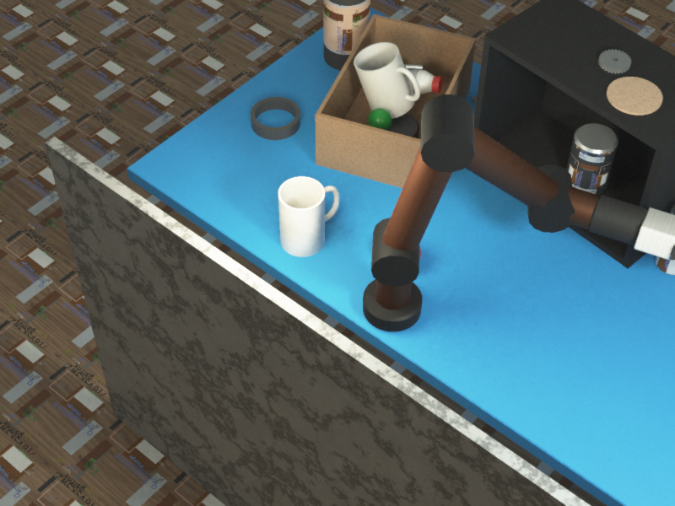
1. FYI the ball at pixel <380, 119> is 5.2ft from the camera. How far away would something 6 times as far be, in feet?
31.2ft
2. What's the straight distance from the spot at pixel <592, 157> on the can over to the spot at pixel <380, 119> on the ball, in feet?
~1ft
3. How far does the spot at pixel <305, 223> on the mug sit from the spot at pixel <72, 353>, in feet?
~2.4ft
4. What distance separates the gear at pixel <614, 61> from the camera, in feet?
~4.6ft
